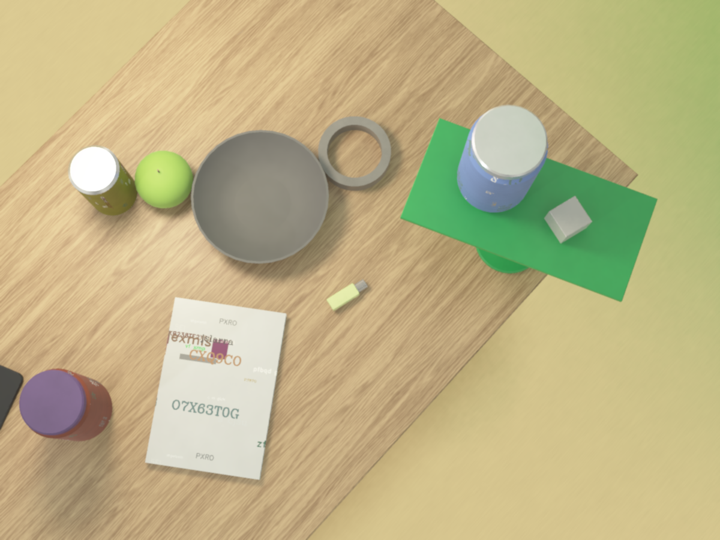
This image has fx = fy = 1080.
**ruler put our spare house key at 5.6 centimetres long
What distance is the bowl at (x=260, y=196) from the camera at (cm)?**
149.7 centimetres

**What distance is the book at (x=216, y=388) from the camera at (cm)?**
144 centimetres

